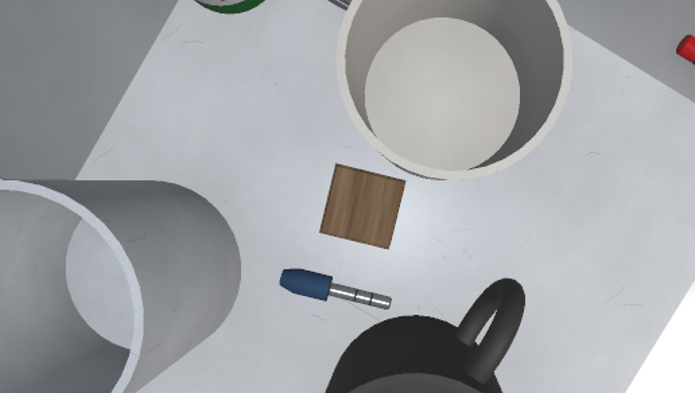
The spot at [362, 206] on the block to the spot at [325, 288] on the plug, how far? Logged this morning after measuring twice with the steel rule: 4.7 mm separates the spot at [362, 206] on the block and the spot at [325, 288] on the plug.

I think there's been a mix-up: it looks like 4.7 cm, not 4.7 mm.

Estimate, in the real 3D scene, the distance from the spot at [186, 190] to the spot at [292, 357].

Around 9.4 cm

